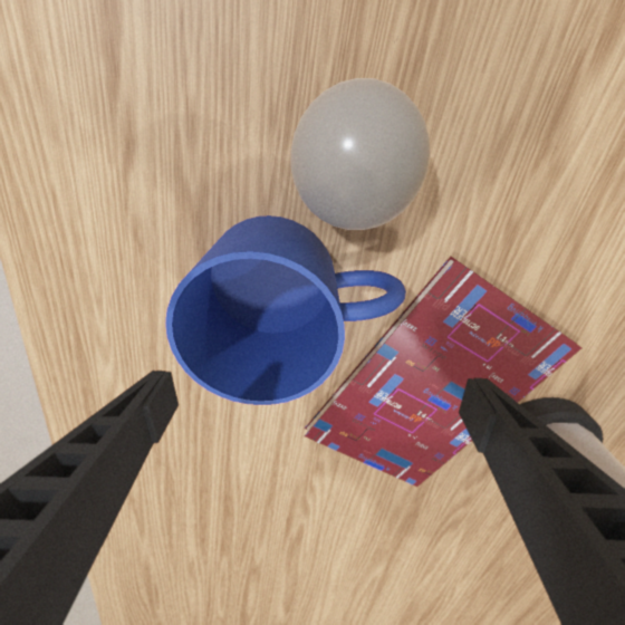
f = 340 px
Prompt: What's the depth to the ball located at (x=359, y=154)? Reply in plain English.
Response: Estimated at 0.135 m.

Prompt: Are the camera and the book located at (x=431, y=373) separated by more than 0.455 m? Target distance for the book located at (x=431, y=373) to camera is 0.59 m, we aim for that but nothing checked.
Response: no

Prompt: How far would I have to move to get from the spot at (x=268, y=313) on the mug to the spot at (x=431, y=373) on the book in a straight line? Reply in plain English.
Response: About 0.131 m, straight-line.

